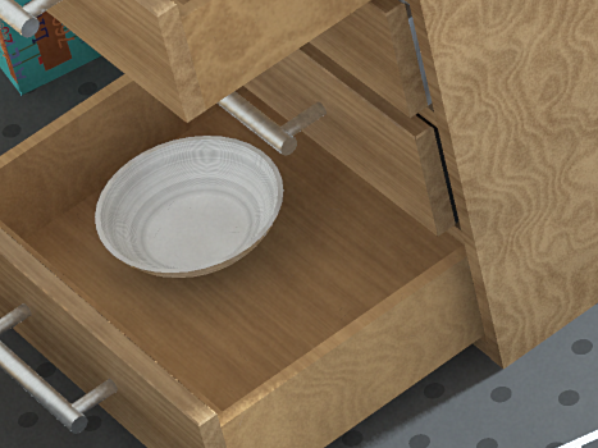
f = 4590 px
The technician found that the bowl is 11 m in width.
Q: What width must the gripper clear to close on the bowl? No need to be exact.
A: About 11 cm, going by the photo. Is 11 m a typo?
